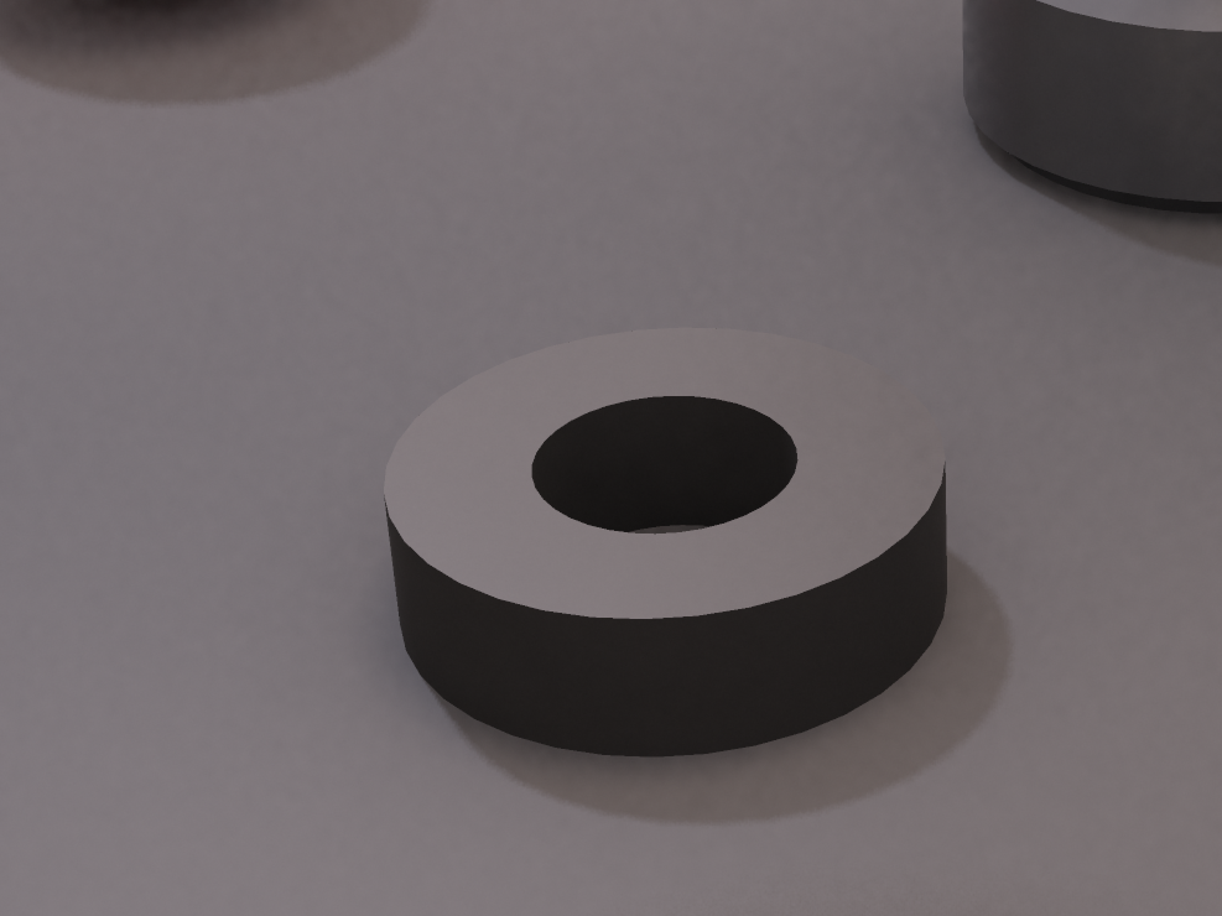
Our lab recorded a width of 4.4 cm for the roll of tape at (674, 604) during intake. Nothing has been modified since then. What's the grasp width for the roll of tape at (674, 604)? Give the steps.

True size ≈ 4.4 cm (as stated)
So the width is 4.4 cm.
